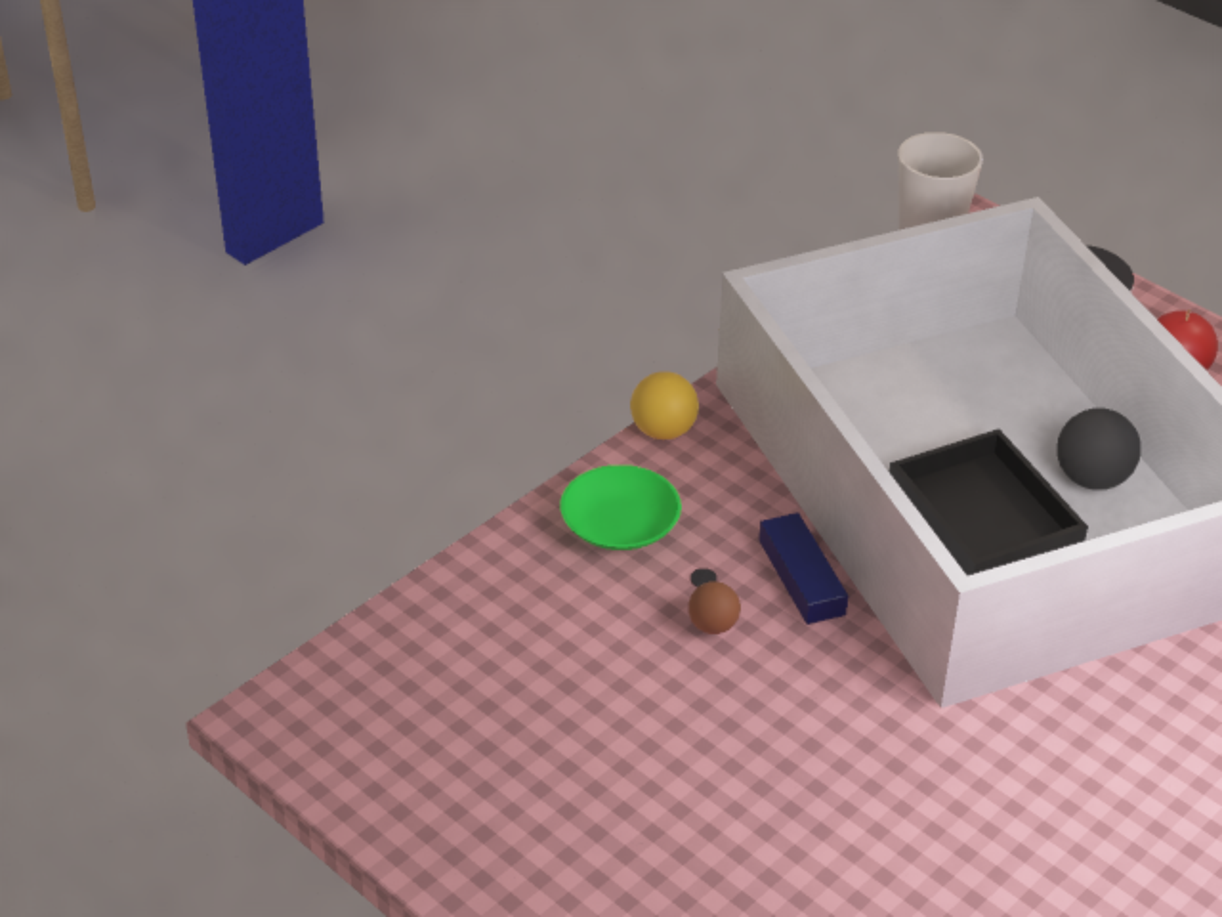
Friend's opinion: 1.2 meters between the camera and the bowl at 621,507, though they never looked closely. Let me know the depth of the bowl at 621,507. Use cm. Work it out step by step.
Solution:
True size ≈ 9.4 cm
Endpoints: (562, 507), (680, 507)
Size in pixels = 680 - 562 = 118 px
Focal length ≈ 2170 px
Distance from the camera = focal length · true size / size in pixels = 2170 · 9.4 / 118 = 172.9 cm
